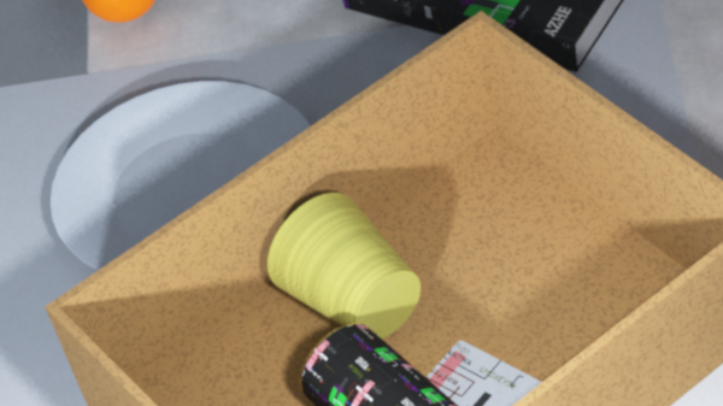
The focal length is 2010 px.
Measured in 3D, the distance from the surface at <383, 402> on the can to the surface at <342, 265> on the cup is 0.12 m.
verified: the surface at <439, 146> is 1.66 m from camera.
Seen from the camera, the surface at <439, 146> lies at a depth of 1.66 m.
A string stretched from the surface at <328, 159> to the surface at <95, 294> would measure 0.22 m.
